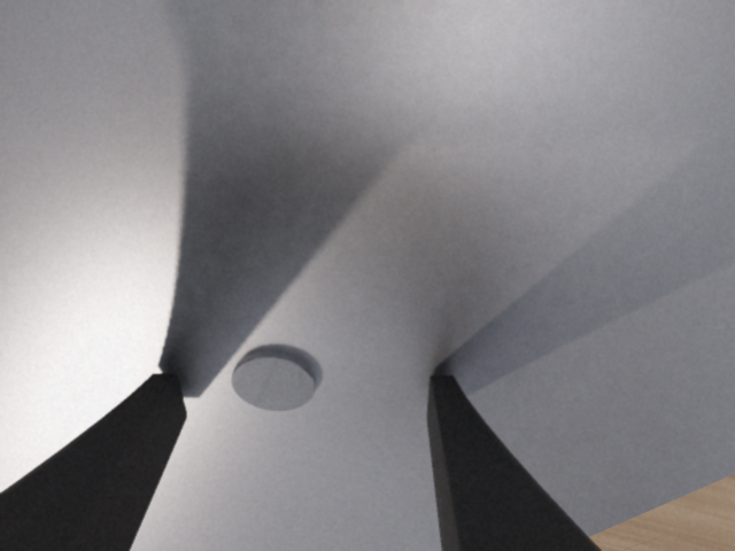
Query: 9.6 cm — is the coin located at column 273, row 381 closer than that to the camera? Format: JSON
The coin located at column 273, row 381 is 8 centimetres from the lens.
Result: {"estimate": true}
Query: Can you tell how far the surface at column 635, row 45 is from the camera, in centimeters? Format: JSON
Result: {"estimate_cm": 4.9}
